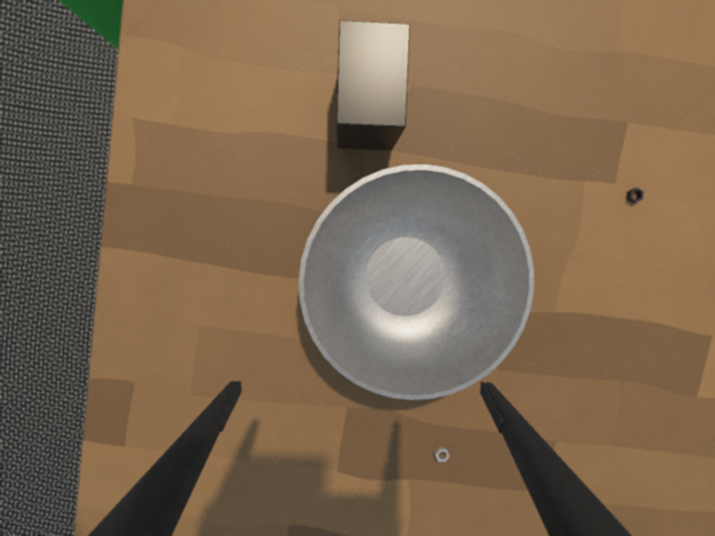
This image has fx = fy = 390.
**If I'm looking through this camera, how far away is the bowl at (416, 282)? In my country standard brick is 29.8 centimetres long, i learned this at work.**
~28.8 centimetres

